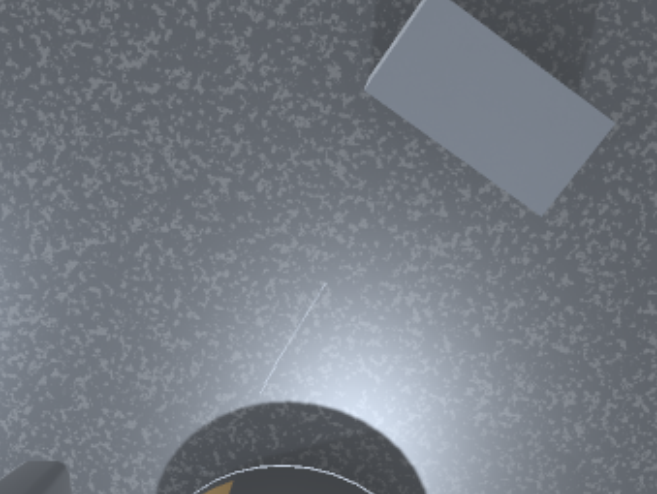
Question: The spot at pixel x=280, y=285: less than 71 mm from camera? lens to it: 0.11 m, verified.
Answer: No

